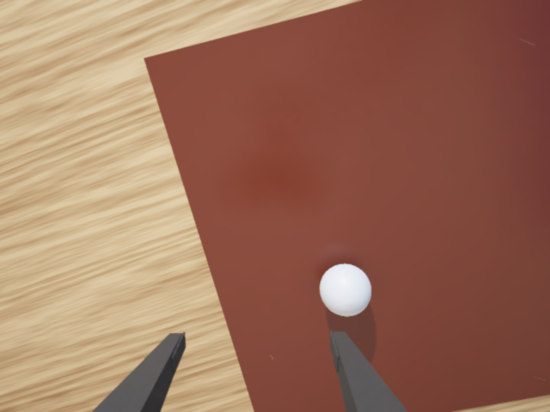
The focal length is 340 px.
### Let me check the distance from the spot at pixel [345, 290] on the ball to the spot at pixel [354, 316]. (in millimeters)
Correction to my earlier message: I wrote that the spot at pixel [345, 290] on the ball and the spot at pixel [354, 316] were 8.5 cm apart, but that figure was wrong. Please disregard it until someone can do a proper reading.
Estimated: 62 millimeters.

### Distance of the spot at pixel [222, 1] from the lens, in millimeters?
About 232 millimeters.

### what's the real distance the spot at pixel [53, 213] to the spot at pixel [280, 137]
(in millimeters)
The distance is about 195 millimeters.

